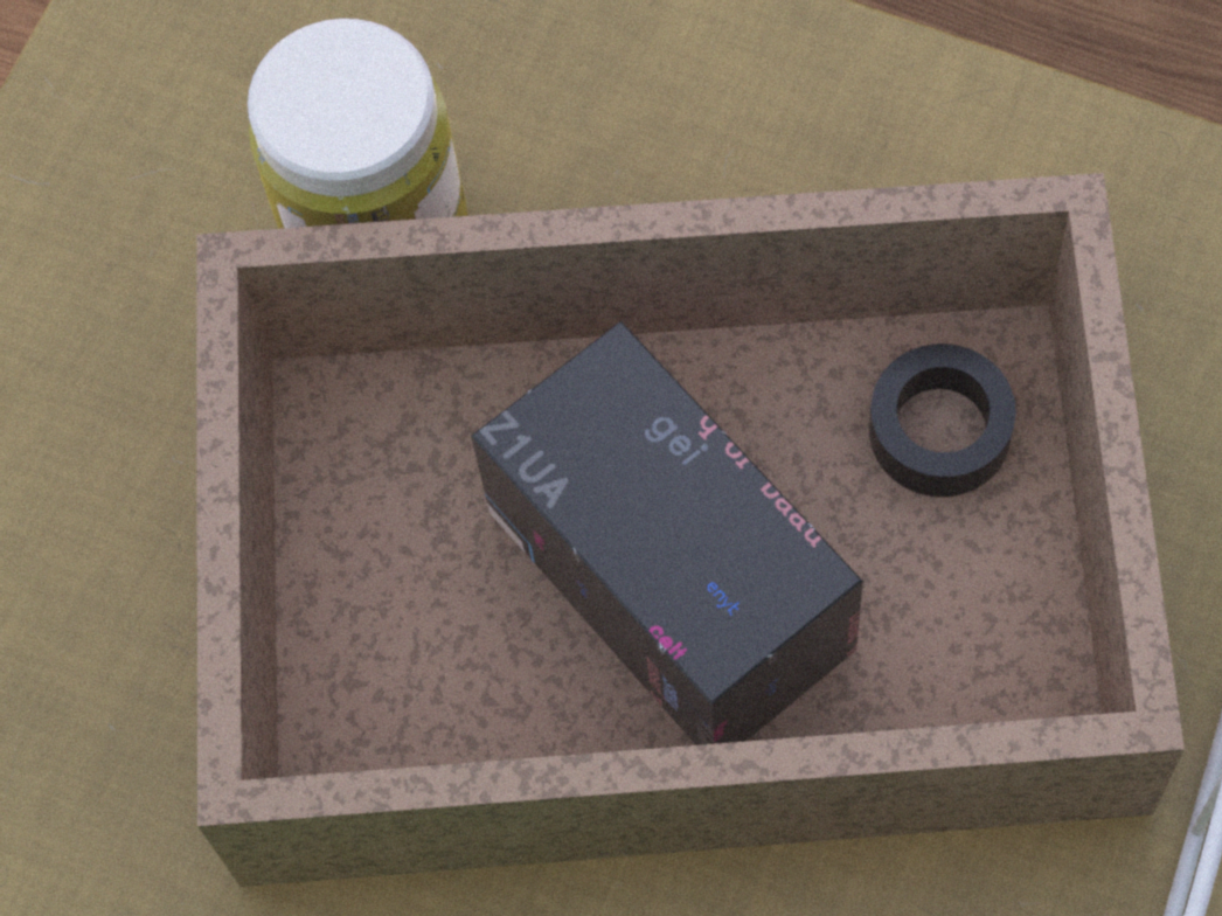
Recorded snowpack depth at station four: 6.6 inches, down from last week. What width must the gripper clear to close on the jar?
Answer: around 2.5 inches
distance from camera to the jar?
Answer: around 36.2 inches
